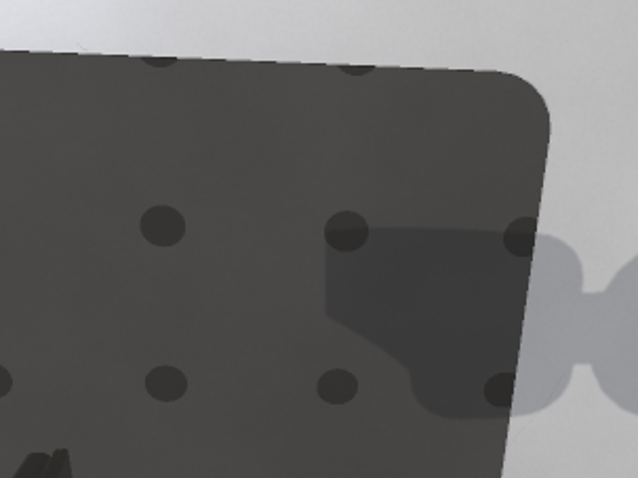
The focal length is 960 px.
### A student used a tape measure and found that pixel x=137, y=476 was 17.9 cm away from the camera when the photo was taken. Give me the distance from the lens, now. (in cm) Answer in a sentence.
Pixel x=137, y=476 is at a depth of 17.9 cm.

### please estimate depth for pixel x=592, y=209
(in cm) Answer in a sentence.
The distance between the lens and pixel x=592, y=209 is 16 cm.

